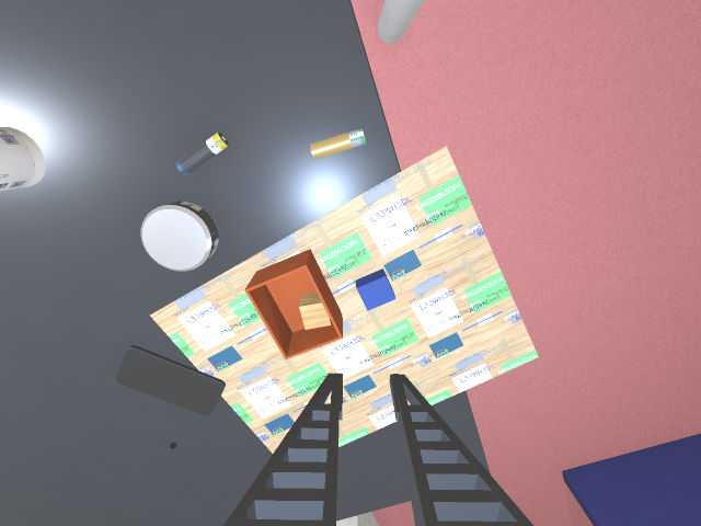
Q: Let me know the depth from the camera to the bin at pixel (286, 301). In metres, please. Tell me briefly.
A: The bin at pixel (286, 301) sits about 0.481 meters away.
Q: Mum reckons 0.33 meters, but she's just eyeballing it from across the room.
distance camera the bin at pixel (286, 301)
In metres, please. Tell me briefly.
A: Around 0.481 meters.
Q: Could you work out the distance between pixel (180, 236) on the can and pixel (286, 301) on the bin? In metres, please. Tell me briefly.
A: 0.162 meters
